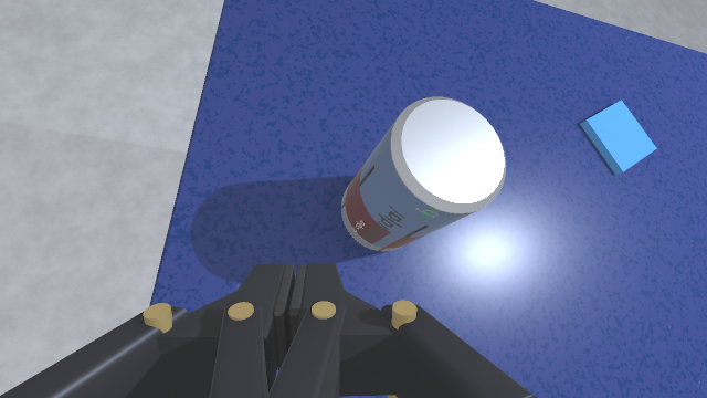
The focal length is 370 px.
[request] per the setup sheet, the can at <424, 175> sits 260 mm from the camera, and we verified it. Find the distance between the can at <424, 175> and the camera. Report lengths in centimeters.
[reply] 26 cm
